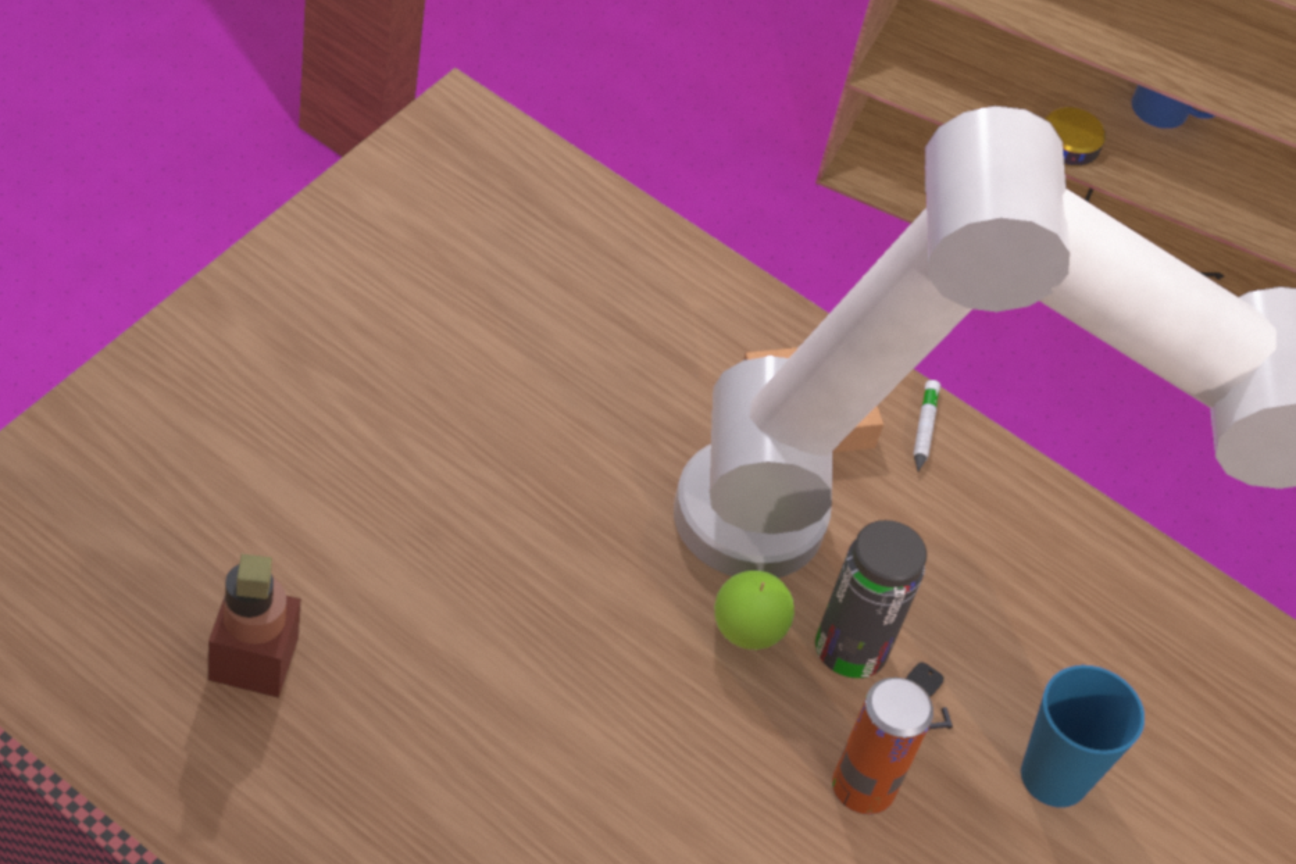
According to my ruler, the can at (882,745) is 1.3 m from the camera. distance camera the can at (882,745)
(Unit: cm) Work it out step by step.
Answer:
Distance from the camera ≈ 130.0 cm (as stated)
Answer: 130.0 cm
